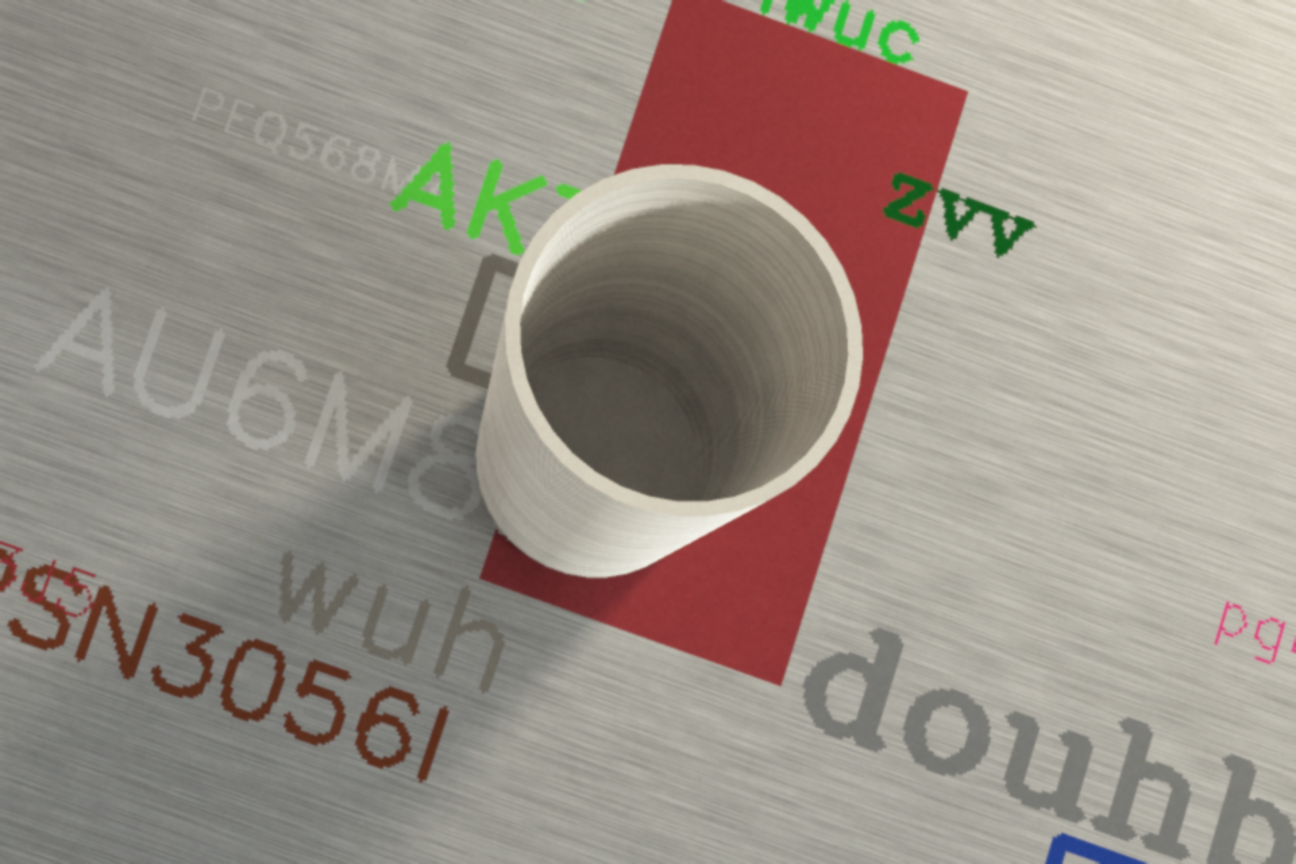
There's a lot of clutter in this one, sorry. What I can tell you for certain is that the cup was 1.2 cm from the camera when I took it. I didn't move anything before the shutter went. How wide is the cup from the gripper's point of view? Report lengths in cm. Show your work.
1.2 cm can't be right, so I'll go by the picture.
Depth: about 116.5 cm
Edges: (565, 204), (735, 517)
Size in the image = sqrt((735 - 565)^2 + (517 - 204)^2) = 356 px
Focal length: about 5810 px
Real size = depth * size in the image / focal length = 116.5 * 356 / 5810 = 7.1 cm
